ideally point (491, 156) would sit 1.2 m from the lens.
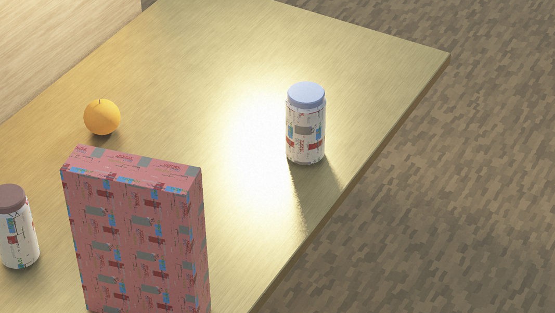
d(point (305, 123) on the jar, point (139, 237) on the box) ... 0.46 m
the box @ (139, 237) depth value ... 1.42 m
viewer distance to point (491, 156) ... 3.22 m
